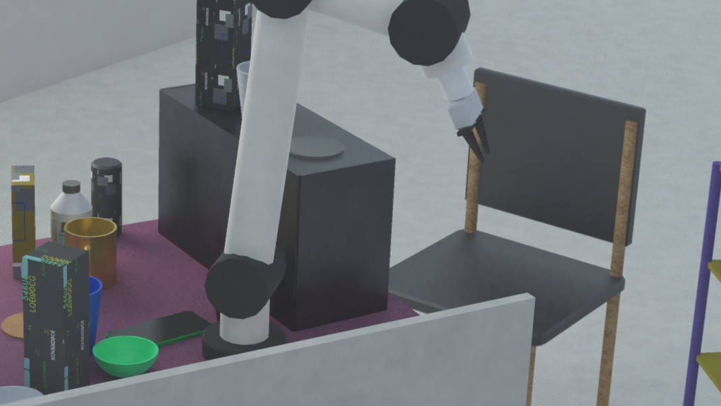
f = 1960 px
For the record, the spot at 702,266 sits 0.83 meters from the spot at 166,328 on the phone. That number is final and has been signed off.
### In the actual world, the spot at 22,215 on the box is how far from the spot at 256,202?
0.39 meters

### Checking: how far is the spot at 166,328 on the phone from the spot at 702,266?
0.83 meters

